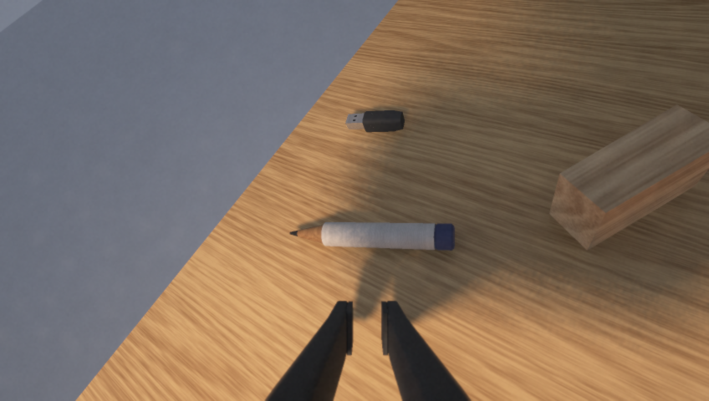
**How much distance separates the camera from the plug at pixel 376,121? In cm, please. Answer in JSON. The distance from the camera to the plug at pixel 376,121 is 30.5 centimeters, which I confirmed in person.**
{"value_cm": 30.5}

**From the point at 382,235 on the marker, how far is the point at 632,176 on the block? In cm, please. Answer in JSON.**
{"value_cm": 13.8}

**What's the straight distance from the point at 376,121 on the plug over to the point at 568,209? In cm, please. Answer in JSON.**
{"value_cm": 15.4}

